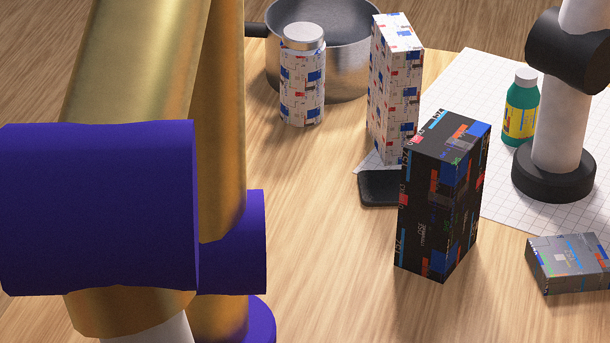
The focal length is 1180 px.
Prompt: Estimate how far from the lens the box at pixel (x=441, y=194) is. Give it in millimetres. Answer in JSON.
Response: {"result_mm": 1302}

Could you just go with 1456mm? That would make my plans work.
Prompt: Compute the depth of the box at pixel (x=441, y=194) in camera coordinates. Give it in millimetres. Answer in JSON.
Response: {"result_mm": 1302}

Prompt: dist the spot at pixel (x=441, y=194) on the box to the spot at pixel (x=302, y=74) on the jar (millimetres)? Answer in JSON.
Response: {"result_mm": 344}

